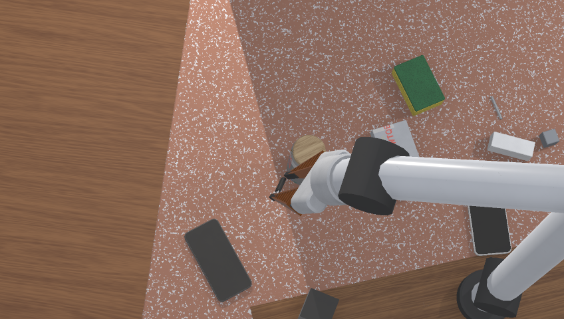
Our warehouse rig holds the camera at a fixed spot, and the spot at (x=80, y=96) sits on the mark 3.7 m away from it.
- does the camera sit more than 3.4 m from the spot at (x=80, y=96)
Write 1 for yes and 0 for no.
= 1
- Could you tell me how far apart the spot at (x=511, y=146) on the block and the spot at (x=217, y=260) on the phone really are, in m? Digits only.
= 0.8
